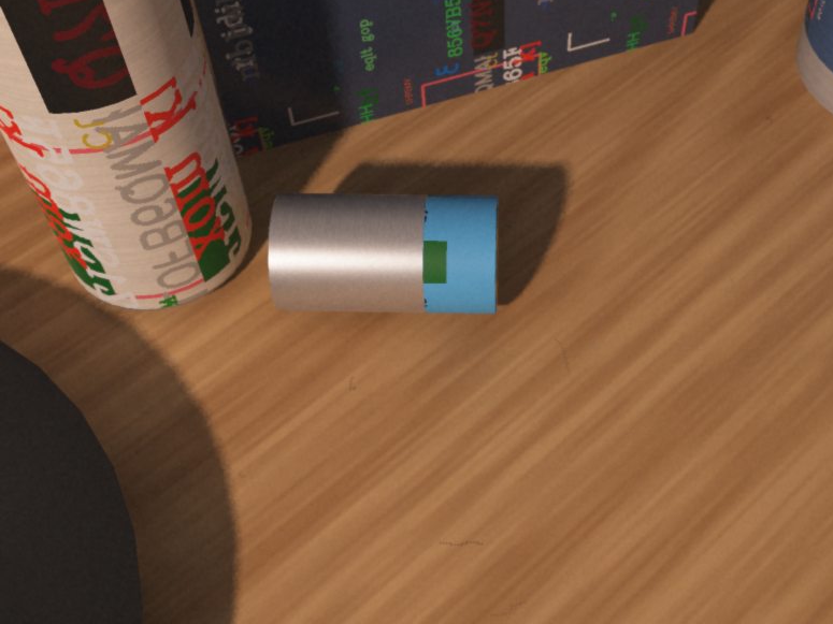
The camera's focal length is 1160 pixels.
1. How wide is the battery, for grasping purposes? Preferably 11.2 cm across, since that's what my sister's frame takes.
That'd be about 3.2 cm.
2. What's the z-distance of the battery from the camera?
The depth is 30.7 cm.
